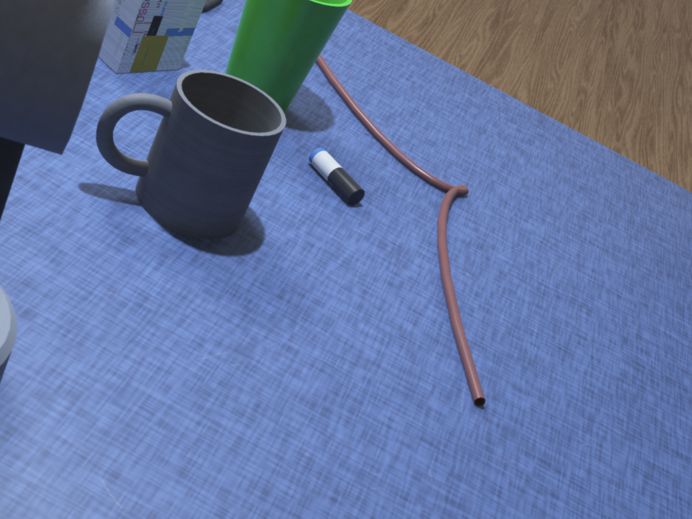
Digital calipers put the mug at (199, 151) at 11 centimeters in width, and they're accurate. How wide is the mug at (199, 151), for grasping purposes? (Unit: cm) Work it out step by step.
Real size = 11.0 cm (from the question)
So the width is 11.0 cm.
